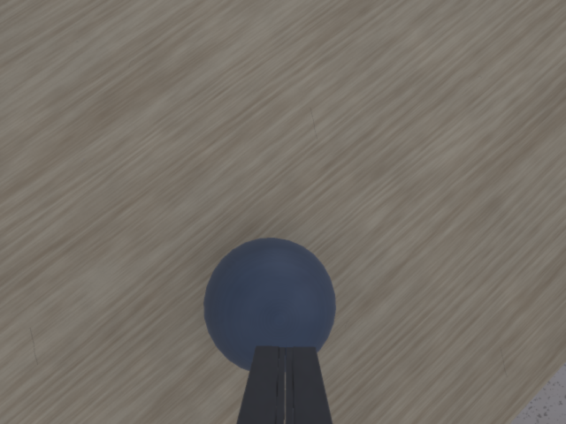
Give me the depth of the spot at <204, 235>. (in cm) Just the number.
20.2

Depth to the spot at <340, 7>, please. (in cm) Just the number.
22.2

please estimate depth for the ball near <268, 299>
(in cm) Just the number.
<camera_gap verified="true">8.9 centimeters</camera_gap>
8.9

